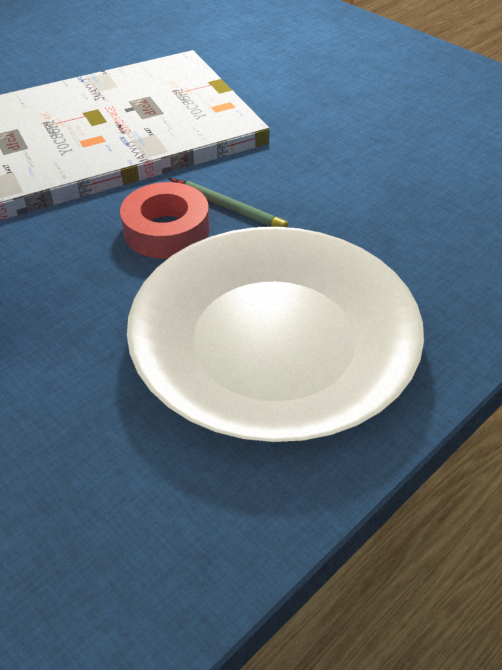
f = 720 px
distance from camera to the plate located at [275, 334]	42 cm
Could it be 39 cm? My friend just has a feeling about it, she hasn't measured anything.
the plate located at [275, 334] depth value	42 cm
